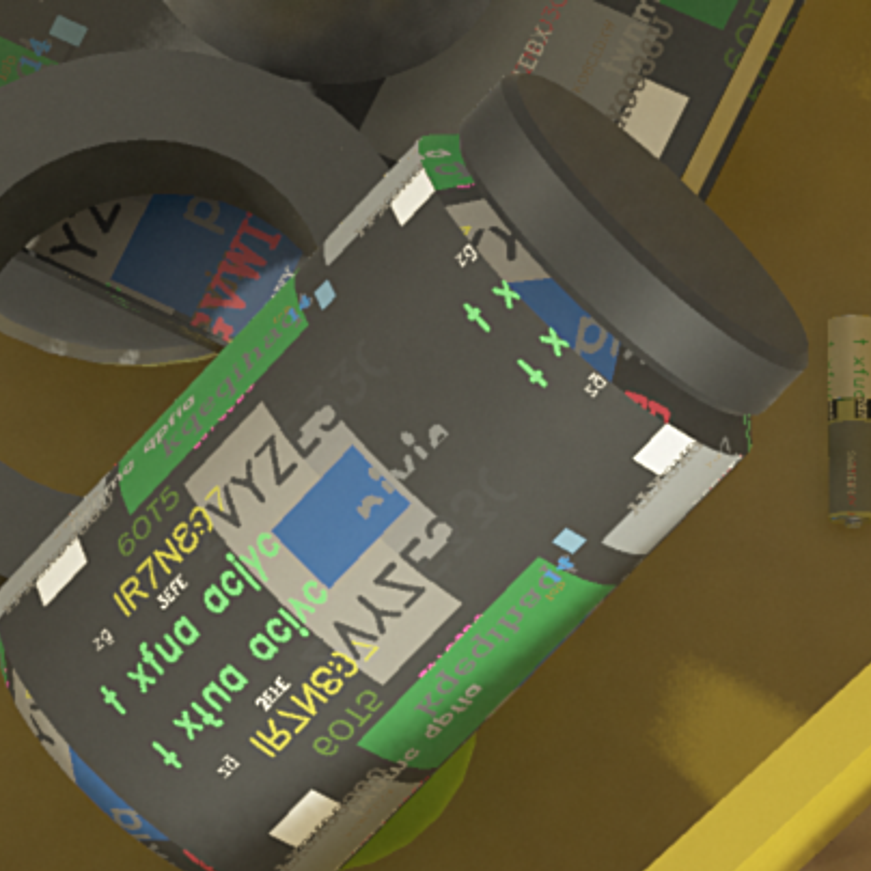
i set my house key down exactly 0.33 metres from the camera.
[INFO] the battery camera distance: 1.08 metres
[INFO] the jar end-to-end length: 0.15 metres
